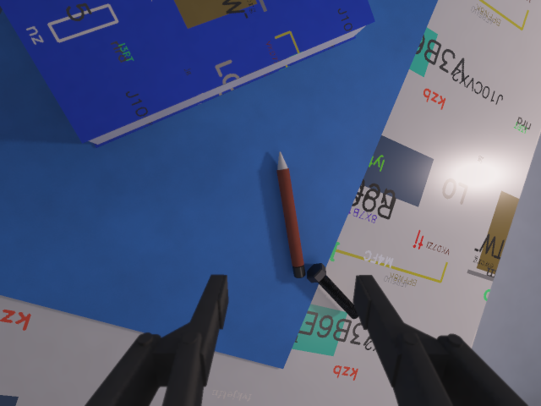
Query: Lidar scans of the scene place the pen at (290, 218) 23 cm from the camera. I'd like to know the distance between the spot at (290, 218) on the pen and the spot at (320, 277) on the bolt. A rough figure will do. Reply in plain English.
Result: Straight-line distance, the spot at (290, 218) on the pen to the spot at (320, 277) on the bolt: 6 cm.
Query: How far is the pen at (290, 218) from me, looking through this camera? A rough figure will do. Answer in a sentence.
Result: Relative to the camera, the pen at (290, 218) sits at a depth of 23 cm.
